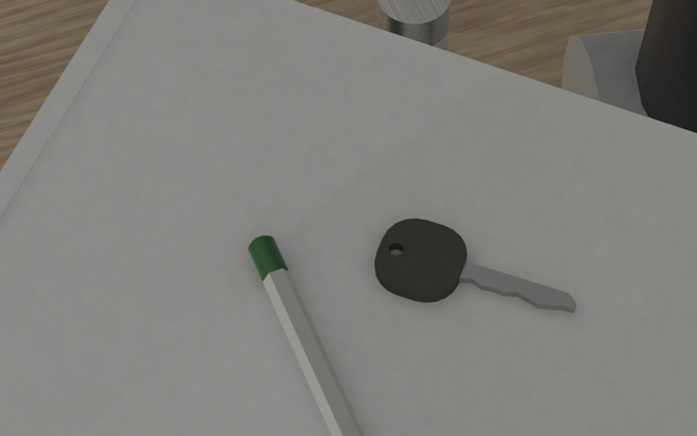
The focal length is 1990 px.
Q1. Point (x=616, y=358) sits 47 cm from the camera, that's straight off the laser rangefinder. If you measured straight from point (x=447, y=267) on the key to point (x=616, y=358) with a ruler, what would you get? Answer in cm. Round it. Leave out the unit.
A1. 5

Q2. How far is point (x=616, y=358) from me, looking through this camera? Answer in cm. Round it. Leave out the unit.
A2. 47

